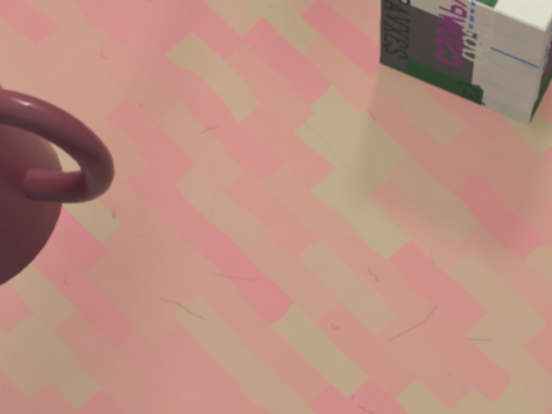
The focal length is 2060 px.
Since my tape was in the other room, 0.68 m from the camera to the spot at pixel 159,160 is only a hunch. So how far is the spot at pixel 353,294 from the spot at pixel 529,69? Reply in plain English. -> Around 0.123 m, point to point.
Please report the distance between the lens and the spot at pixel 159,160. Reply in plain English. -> About 0.929 m from the camera.
